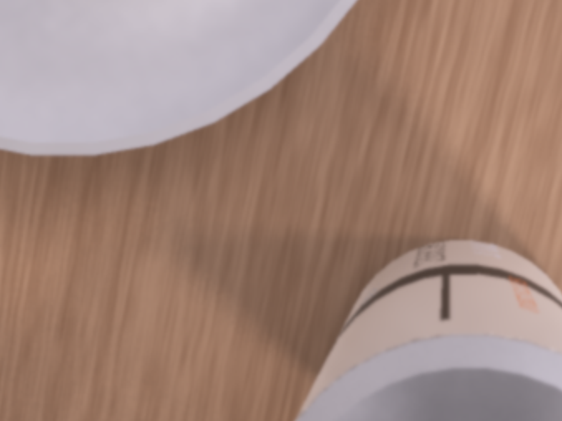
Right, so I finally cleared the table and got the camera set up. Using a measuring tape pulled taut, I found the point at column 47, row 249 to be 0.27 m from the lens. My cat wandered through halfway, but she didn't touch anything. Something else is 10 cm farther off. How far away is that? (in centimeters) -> 37 cm.
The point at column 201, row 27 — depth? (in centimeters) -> 24.3 cm.
